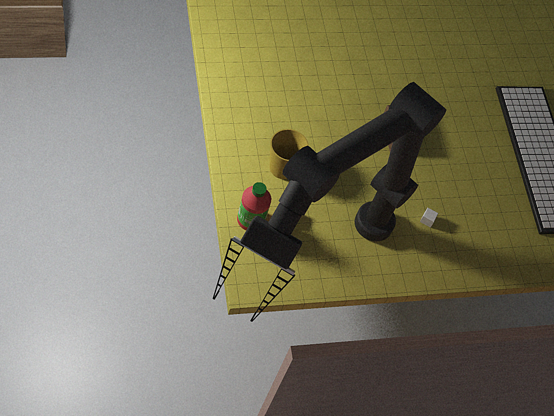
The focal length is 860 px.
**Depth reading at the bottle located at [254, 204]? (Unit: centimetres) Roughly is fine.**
186 cm

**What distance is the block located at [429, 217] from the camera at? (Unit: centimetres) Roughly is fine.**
201 cm

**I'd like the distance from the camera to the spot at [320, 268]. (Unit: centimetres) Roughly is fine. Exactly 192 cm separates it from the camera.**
192 cm

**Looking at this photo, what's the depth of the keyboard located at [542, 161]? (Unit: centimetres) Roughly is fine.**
216 cm

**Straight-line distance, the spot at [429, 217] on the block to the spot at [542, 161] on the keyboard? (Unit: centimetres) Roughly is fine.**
37 cm

